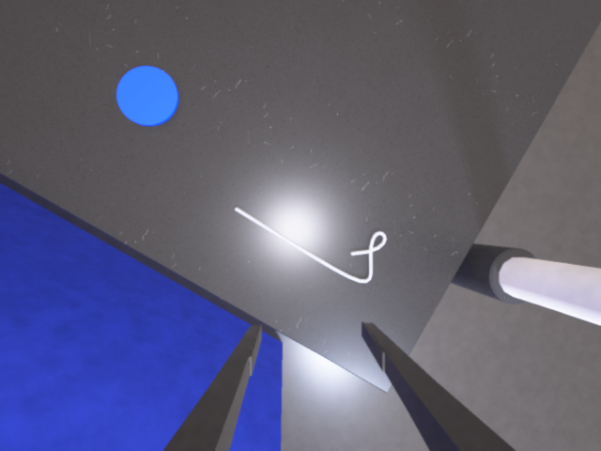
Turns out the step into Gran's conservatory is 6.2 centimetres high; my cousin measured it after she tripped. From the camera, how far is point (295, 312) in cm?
38.8 centimeters.

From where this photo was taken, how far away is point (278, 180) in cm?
38.5 centimeters.

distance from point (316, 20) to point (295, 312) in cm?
45.9 centimeters.

